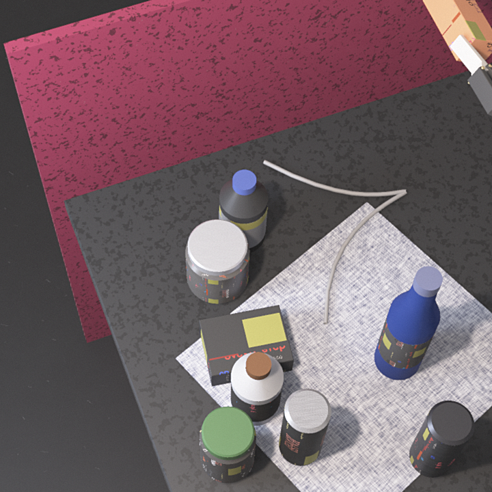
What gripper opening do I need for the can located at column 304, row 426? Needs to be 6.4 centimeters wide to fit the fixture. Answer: Edge to edge, the can located at column 304, row 426 spans 5 centimeters.
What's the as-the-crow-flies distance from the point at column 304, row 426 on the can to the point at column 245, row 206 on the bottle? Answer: Measured point to point, the point at column 304, row 426 on the can and the point at column 245, row 206 on the bottle are 30.8 centimeters apart.
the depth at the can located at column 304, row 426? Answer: The distance from the camera to the can located at column 304, row 426 is 116.6 centimeters.
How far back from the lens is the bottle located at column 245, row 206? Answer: The depth of the bottle located at column 245, row 206 is 133.2 centimeters.
